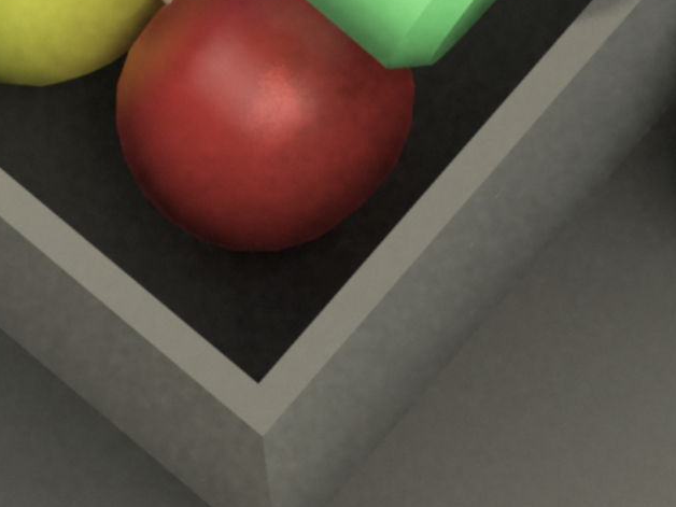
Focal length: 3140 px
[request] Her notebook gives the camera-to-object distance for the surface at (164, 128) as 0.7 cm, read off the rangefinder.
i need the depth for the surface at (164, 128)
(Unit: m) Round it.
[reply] Roughly 0.7 meters. The 0.7 cm figure must have the wrong number or unit.
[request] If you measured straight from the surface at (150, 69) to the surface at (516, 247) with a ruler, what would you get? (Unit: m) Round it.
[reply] 0.09 meters
